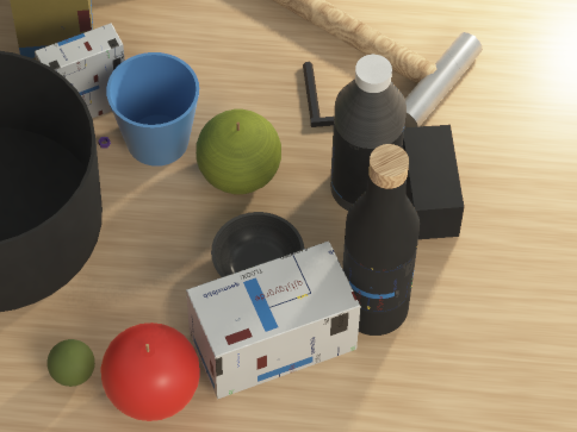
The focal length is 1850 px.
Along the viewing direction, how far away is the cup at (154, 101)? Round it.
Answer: 1.7 m
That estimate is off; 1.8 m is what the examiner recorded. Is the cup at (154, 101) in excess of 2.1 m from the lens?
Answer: no
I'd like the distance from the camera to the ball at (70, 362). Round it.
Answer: 1.6 m
